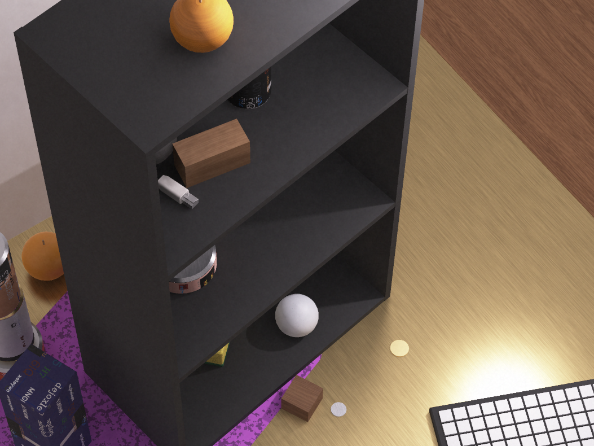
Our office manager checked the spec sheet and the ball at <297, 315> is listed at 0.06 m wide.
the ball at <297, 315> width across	0.06 m.
